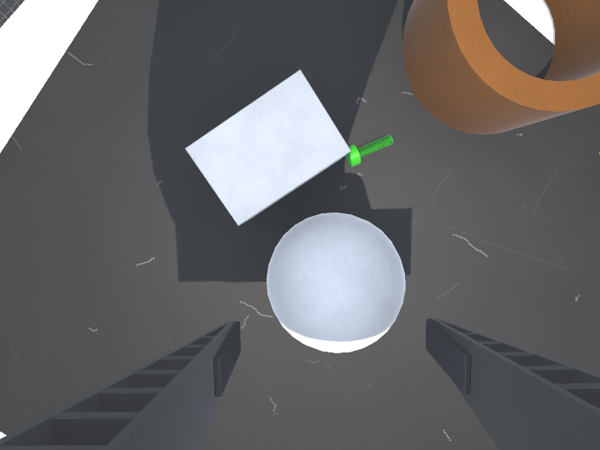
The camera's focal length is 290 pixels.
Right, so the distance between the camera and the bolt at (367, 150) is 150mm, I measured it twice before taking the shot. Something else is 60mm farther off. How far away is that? It works out to 210mm.
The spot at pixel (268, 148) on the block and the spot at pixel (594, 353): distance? 225mm
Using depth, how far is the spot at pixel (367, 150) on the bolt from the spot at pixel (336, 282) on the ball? Straight line: 79mm.
